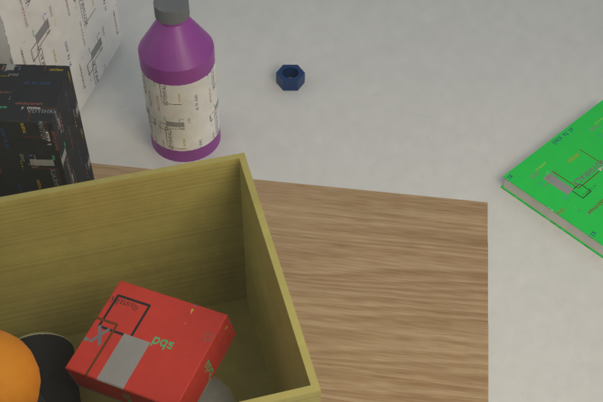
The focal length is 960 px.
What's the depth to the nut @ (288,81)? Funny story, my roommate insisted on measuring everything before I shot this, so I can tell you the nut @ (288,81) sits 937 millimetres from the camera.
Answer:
937 millimetres
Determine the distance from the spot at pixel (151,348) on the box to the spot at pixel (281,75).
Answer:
396 millimetres
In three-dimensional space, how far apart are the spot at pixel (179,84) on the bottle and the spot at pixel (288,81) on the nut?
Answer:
157 millimetres
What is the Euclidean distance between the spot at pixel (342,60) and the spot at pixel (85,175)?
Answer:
318 millimetres
